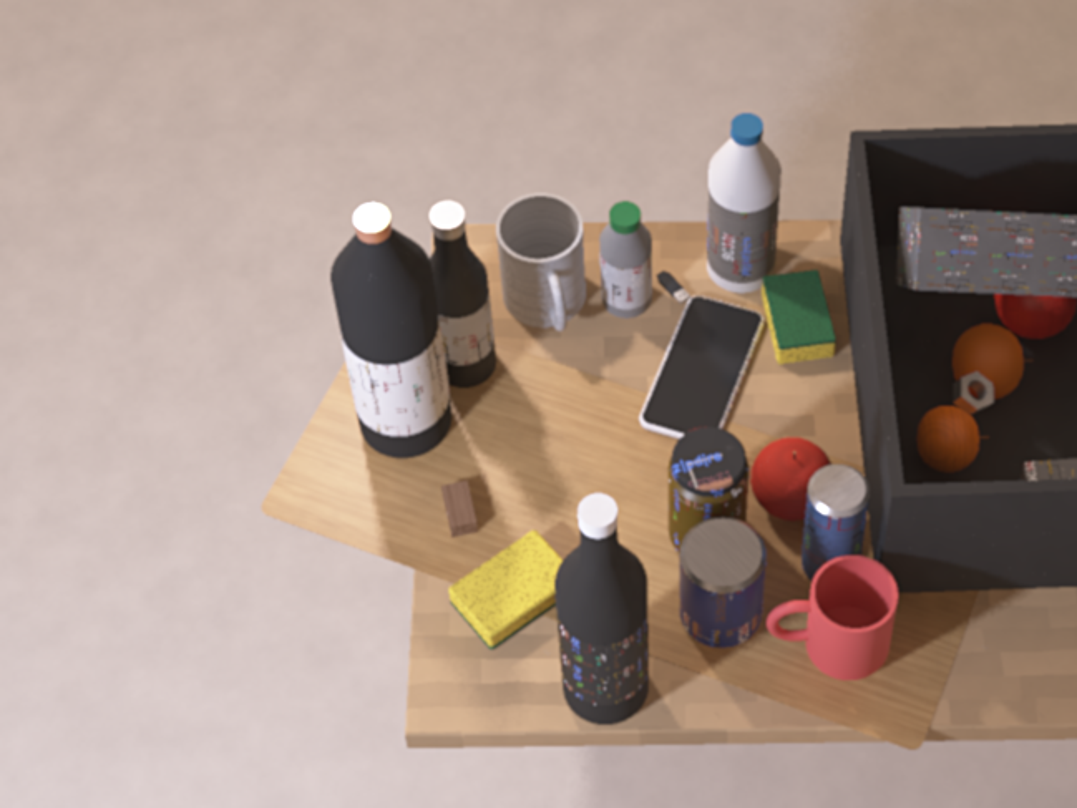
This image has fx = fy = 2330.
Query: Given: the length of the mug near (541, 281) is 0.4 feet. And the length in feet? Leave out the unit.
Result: 0.4
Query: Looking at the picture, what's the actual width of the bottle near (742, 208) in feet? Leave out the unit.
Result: 0.2
